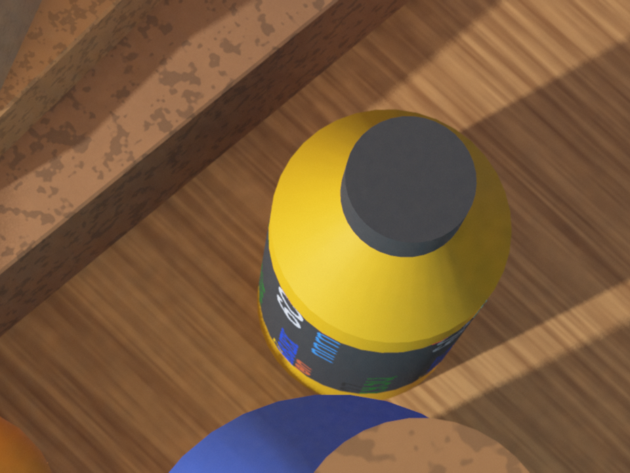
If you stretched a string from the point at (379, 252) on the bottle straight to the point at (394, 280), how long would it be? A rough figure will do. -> 1 centimetre.
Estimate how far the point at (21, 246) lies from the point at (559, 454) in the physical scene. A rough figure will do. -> 17 centimetres.
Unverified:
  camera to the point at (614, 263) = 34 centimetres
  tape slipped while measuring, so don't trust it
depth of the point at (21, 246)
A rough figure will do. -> 44 centimetres.
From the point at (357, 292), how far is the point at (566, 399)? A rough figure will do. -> 12 centimetres.
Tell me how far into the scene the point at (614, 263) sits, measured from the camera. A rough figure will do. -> 51 centimetres.
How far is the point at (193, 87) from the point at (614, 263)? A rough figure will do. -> 14 centimetres.
